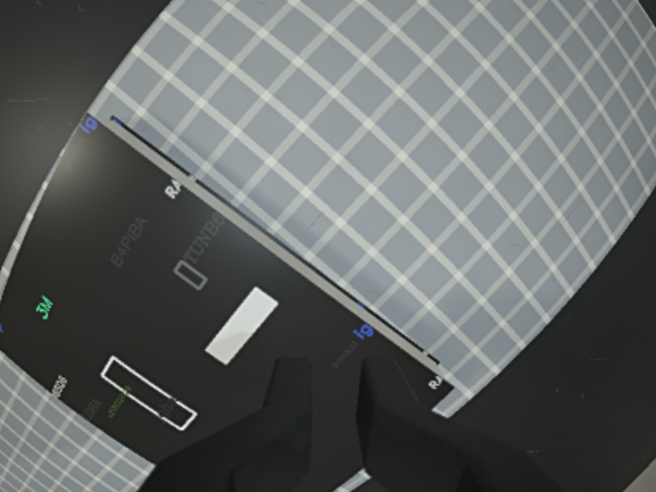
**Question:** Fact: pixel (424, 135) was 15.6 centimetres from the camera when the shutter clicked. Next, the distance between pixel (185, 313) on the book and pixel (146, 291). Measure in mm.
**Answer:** approx. 17 millimeters

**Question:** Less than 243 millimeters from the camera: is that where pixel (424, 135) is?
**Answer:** yes

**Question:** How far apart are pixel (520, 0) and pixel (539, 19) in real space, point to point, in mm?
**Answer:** approx. 12 millimeters

